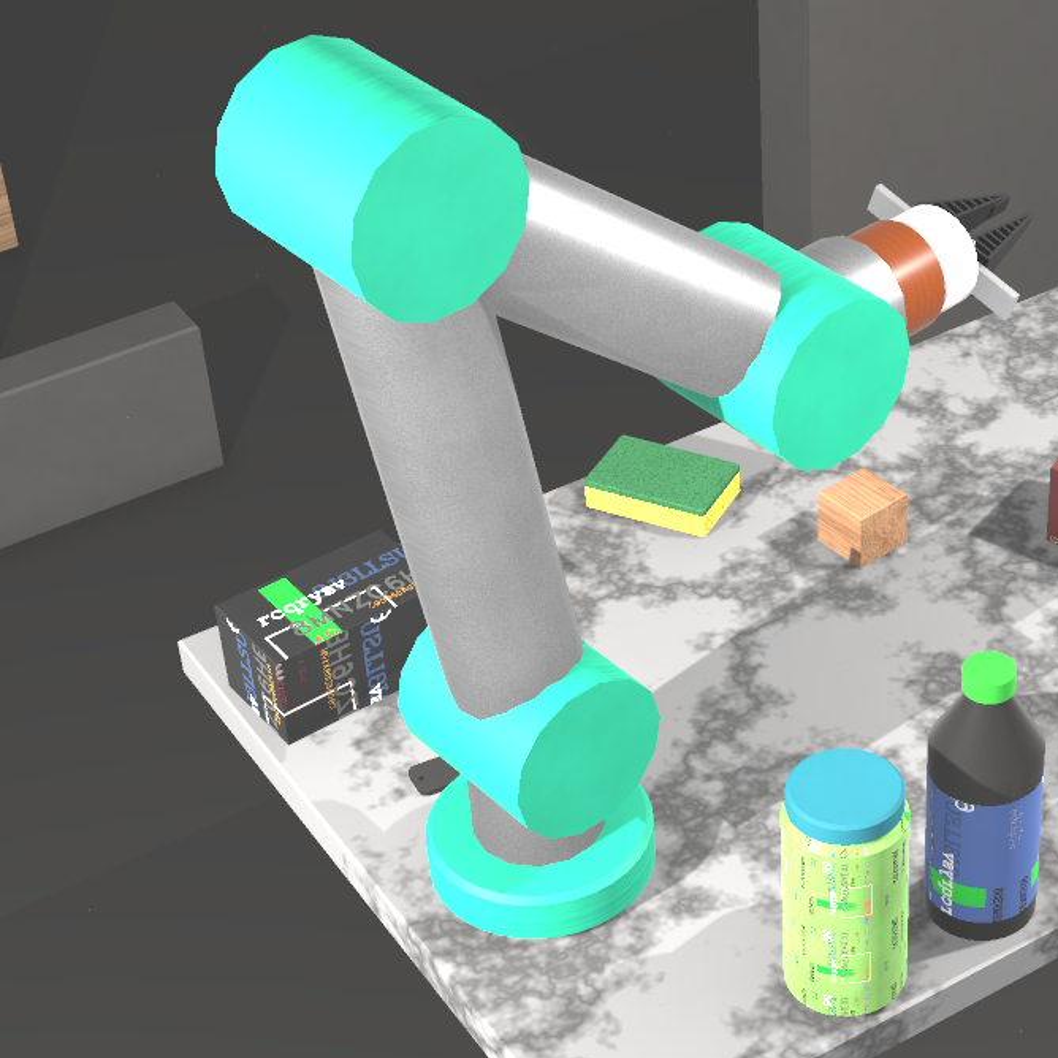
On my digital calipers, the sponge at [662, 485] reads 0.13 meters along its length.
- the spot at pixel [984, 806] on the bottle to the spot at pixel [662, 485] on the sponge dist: 0.61 meters
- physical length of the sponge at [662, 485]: 0.13 meters
